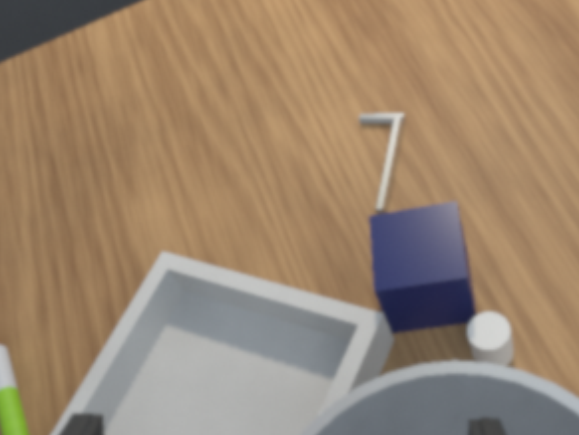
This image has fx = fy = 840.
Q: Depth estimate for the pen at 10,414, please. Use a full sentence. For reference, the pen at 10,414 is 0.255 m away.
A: The range from the camera to the pen at 10,414 is 0.255 m.
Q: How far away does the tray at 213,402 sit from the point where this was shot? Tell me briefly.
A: The scene depth at the tray at 213,402 is 0.242 m.
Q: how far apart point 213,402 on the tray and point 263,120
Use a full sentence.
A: The straight-line distance between point 213,402 on the tray and point 263,120 is 0.109 m.
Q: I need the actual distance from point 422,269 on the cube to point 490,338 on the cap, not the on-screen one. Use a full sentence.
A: Point 422,269 on the cube and point 490,338 on the cap are 0.025 m apart.
